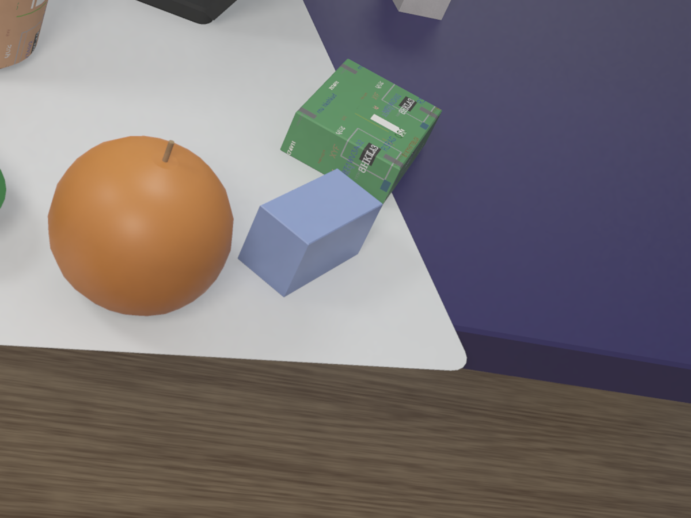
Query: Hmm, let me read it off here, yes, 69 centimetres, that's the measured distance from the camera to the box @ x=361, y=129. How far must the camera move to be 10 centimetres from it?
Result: 59 centimetres.
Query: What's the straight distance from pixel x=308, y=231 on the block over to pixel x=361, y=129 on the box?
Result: 12.4 centimetres.
